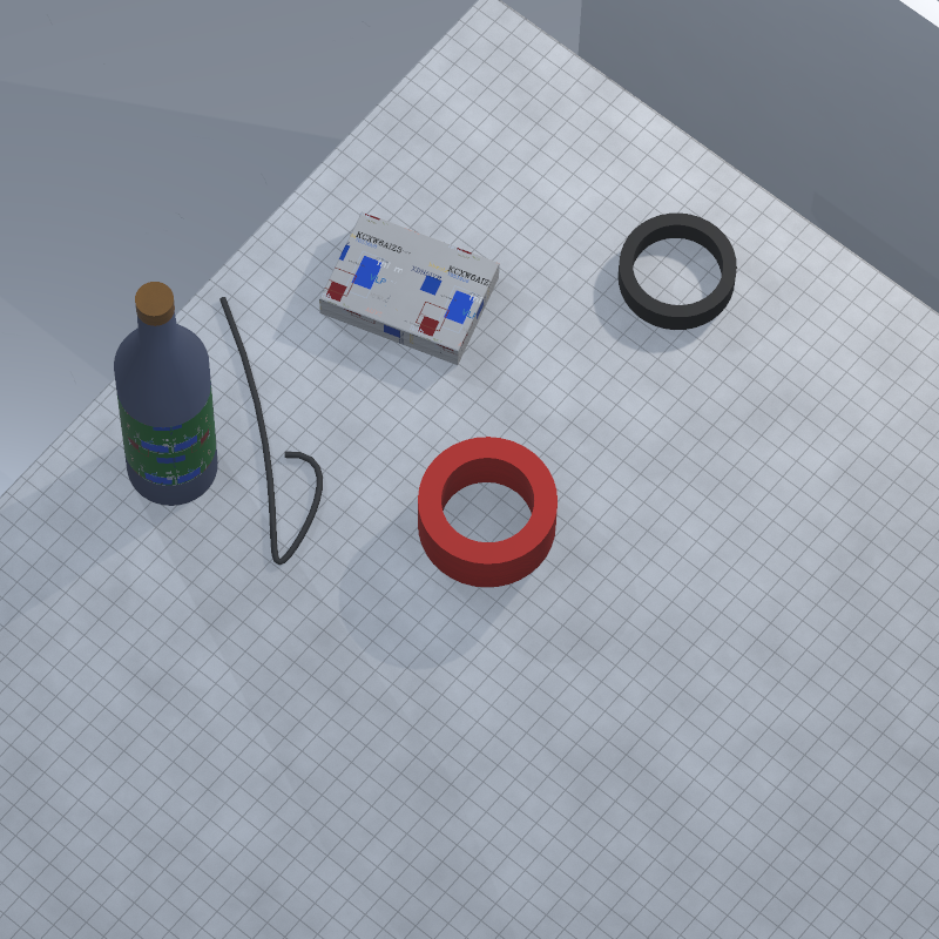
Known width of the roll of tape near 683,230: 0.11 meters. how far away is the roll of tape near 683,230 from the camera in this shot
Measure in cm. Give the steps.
True span ≈ 11.0 cm (your figure)
Edges: (619, 271), (736, 271)
Span in the image = 736 − 619 = 117 px
Focal length ≈ 4610 px
Distance from the camera = focal length × true span ÷ span in the image = 4610 × 11.0 ÷ 117 = 433.4 cm
